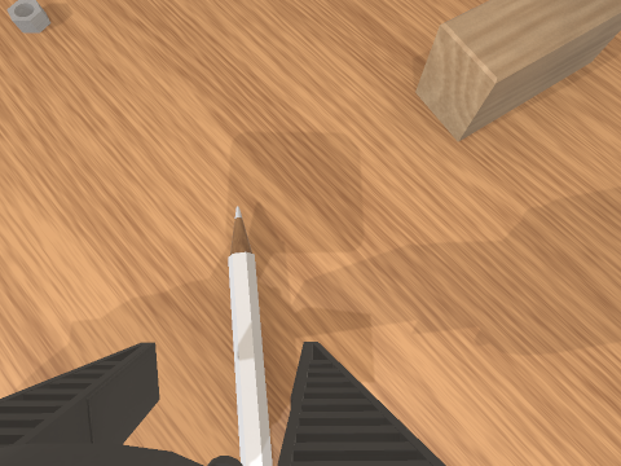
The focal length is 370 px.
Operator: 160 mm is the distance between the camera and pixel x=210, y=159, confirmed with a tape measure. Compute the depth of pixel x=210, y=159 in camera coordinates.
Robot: 160 mm.
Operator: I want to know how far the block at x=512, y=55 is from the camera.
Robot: 128 mm.
